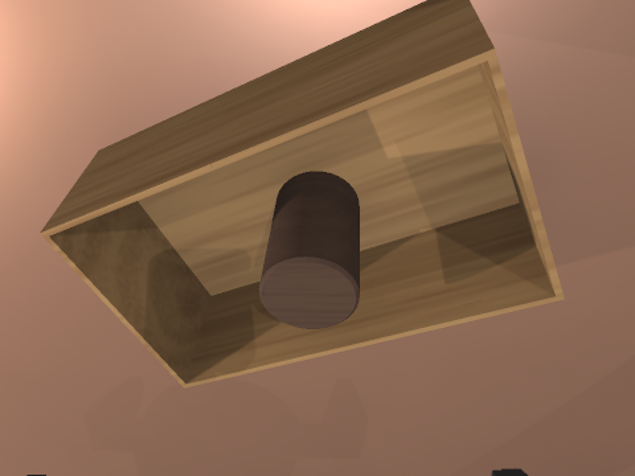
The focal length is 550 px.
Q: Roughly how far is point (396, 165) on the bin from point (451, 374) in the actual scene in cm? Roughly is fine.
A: 12
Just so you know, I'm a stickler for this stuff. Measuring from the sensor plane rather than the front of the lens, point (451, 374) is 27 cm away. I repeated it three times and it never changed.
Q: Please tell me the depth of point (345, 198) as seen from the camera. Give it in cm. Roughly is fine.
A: 19
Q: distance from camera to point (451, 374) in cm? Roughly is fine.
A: 27
